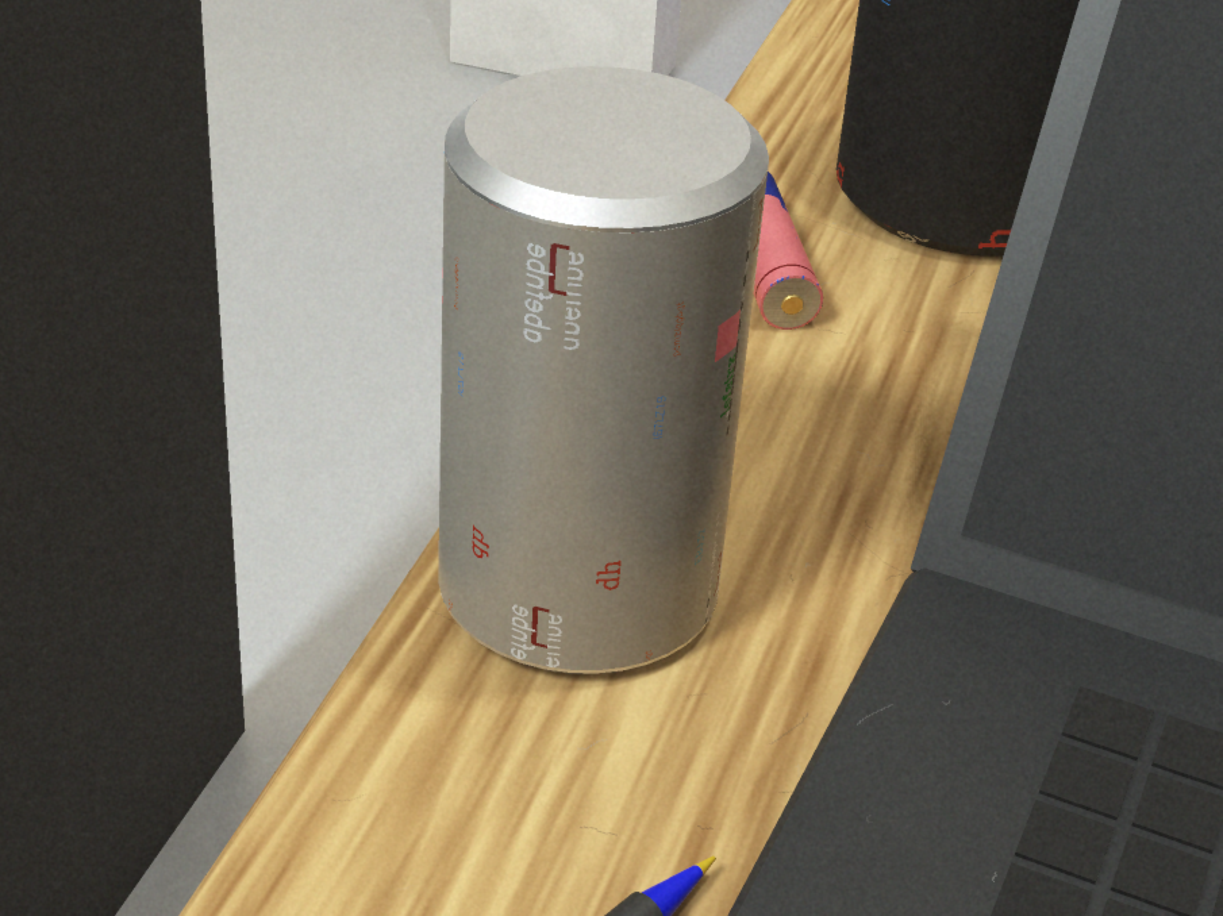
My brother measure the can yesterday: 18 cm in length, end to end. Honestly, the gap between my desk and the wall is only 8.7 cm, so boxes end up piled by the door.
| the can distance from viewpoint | 54.7 cm |
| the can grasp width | 8.6 cm |
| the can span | 18 cm |
